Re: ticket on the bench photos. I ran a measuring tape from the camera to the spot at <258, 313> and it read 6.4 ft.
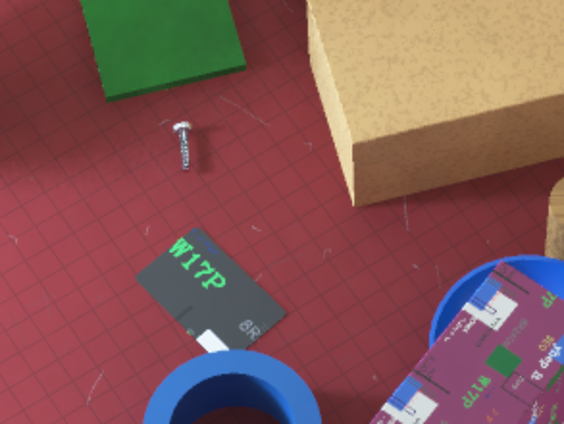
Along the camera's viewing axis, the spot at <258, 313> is 6.4 ft out.
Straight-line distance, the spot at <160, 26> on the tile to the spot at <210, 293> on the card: 0.7 ft.
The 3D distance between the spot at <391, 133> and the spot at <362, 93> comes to 0.1 ft.
